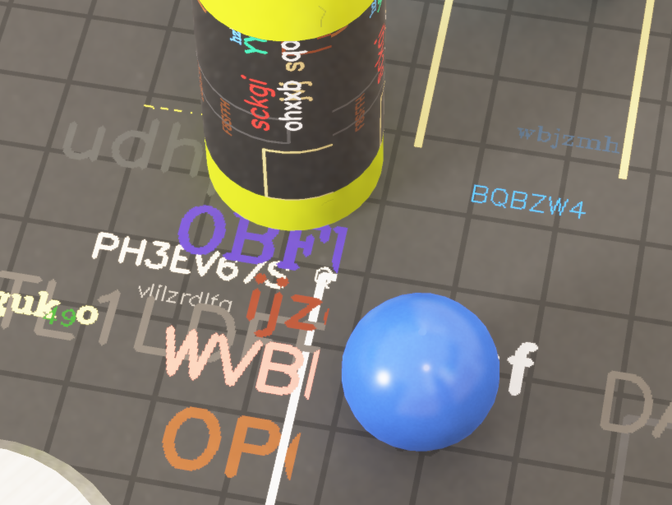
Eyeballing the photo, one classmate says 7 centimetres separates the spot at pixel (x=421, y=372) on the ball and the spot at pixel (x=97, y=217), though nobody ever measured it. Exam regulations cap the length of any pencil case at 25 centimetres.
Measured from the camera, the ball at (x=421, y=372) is 56.9 centimetres away.
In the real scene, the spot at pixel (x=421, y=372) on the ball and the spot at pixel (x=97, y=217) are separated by 11.7 centimetres, point to point.
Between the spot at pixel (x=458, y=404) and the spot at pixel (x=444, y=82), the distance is 12.3 centimetres.
